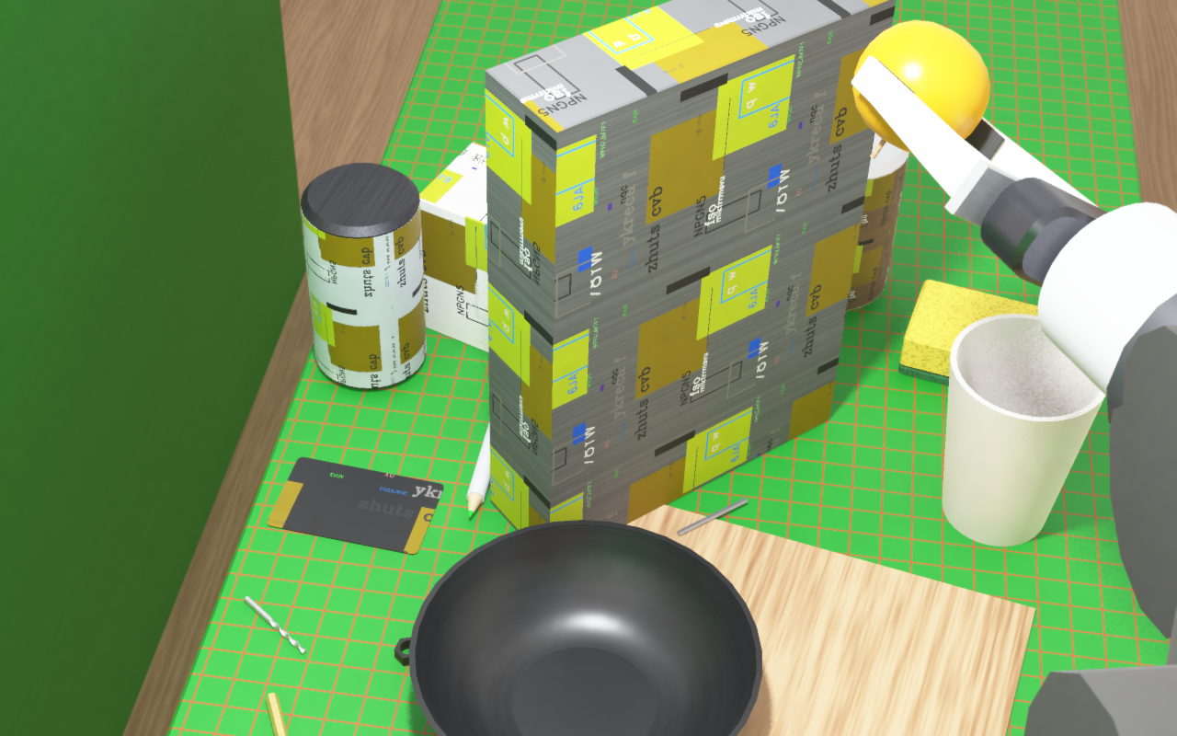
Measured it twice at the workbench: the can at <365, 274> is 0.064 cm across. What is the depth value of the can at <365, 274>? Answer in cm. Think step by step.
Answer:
0.064 cm can't be right, so I'll go by the picture.
Actual span ≈ 6.4 cm
Opposite edges: (308, 278), (422, 273)
Apparent span = √((422 − 308)² + (278 − 273)²) = 114 px
Focal length ≈ 1880 px
Distance from the camera = focal length × actual span / apparent span = 1880 × 6.4 / 114 = 105.5 cm
